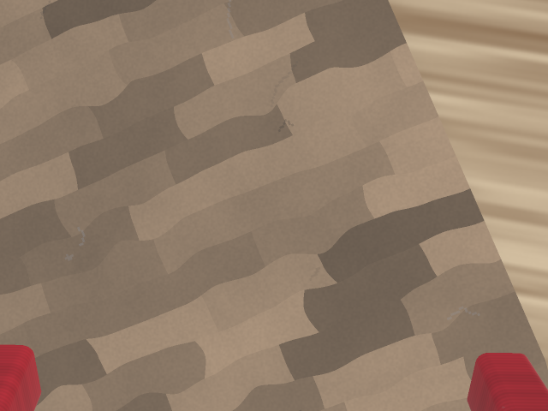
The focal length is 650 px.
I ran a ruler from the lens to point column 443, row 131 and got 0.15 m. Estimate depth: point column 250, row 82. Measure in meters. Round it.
0.15 m from the camera.
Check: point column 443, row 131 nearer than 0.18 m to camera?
Yes.
